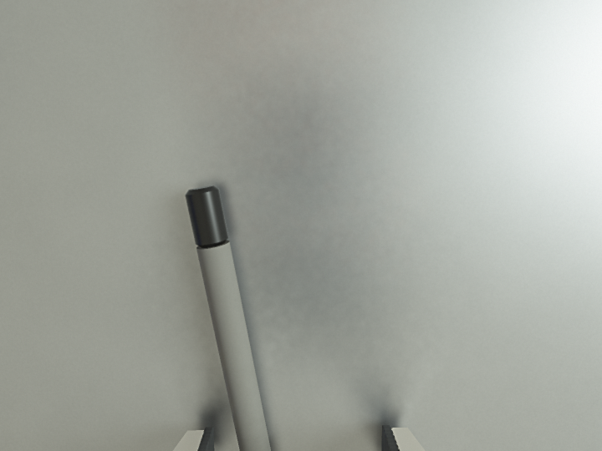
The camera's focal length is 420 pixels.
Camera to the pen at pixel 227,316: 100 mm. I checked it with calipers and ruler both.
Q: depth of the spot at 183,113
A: 99 mm
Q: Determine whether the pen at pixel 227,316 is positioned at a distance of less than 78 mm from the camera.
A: no
